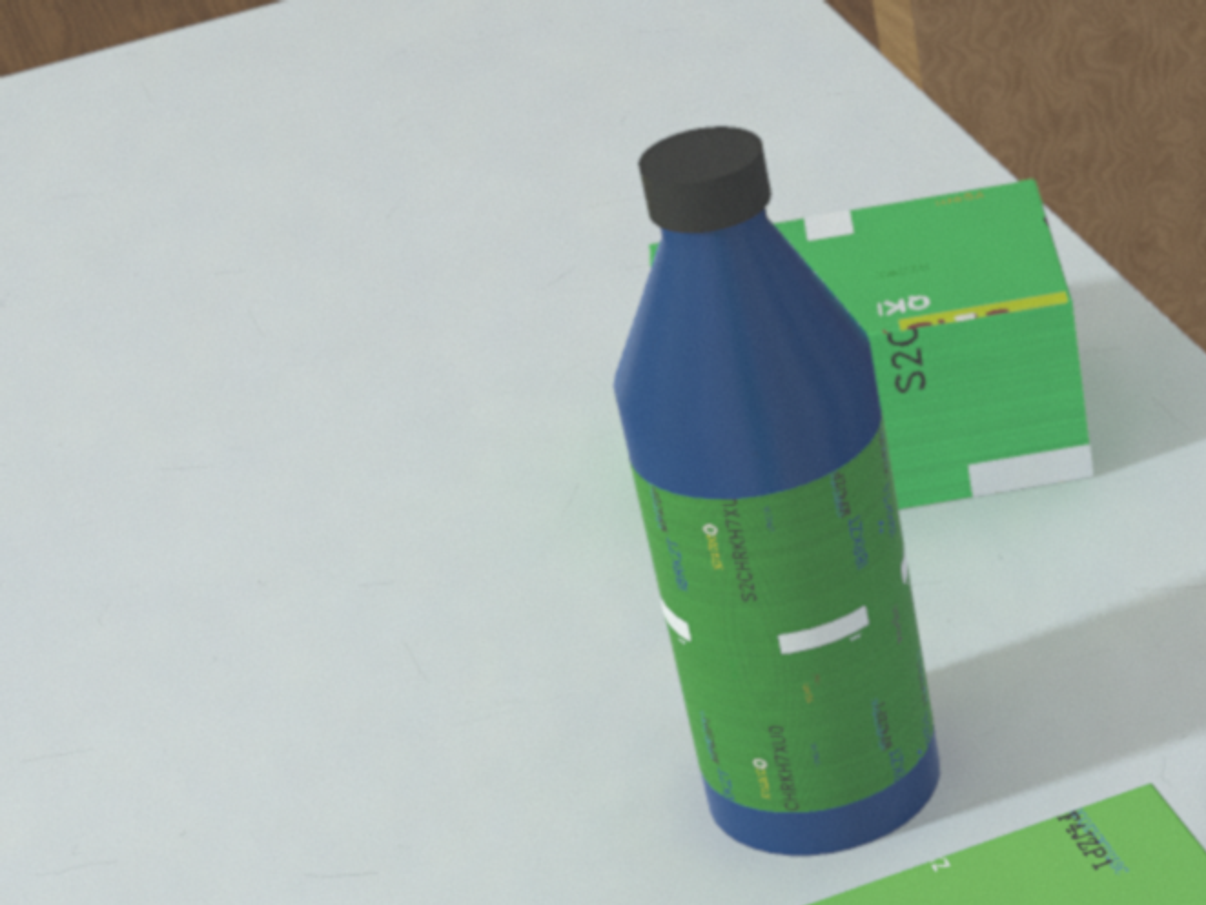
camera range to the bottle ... 70.9 centimetres
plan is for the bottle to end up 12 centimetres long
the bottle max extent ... 19.4 centimetres
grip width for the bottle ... 6.3 centimetres
